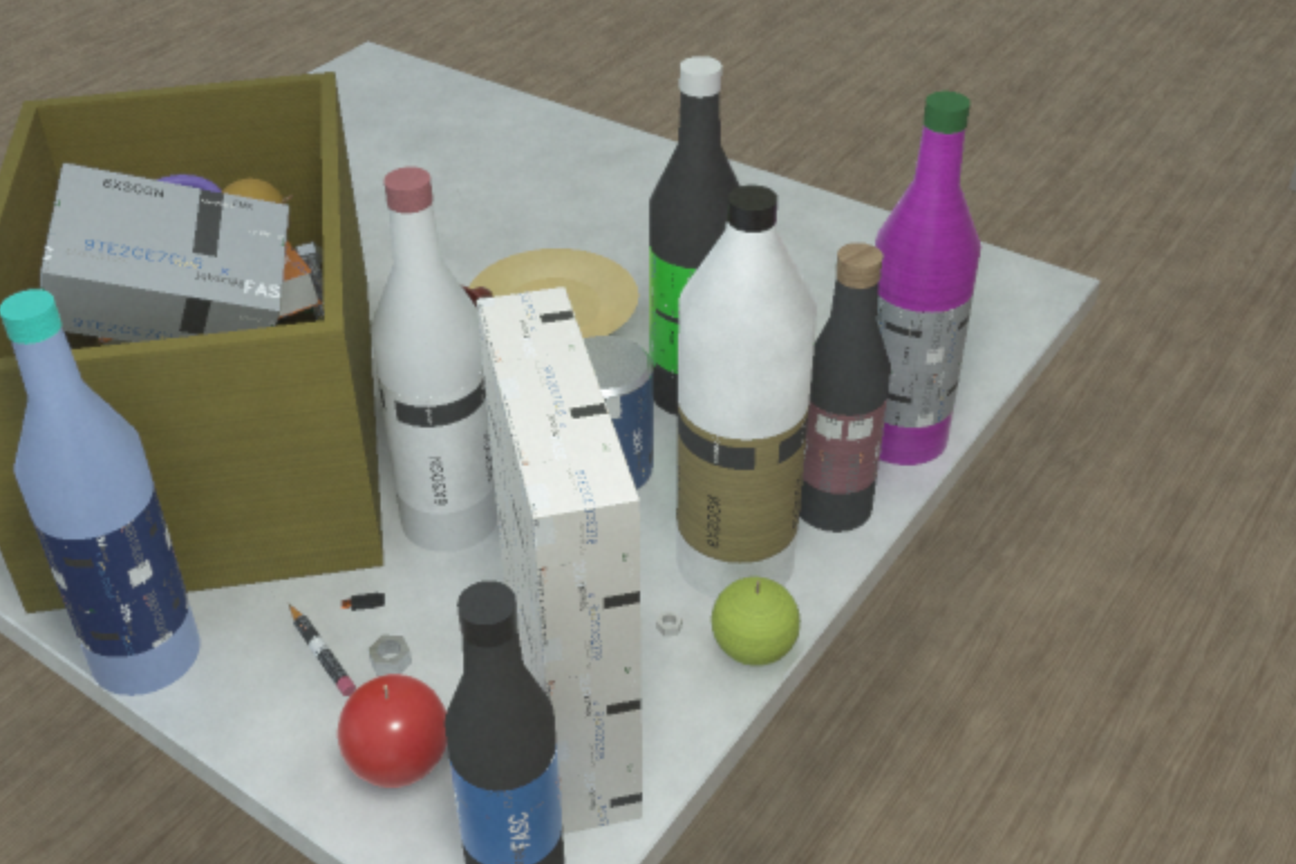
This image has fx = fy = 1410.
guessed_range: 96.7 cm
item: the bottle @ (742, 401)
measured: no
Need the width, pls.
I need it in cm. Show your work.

Depth ~ 91.3 cm
Opposite edges: (680, 391), (810, 393)
Span in the image = sqrt((810 - 680)**2 + (393 - 391)**2) = 130 px
True span = depth * span in the image / focal length = 91.3 * 130 / 1410 = 8.4 cm
